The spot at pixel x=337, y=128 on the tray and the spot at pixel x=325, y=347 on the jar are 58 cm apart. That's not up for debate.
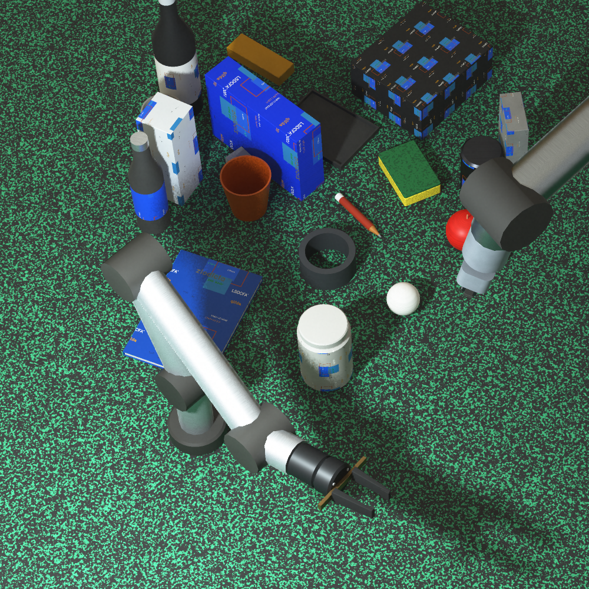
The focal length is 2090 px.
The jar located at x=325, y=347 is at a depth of 339 cm.
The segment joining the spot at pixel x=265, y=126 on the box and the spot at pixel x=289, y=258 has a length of 23 cm.
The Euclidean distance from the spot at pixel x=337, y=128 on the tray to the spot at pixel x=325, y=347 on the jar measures 58 cm.
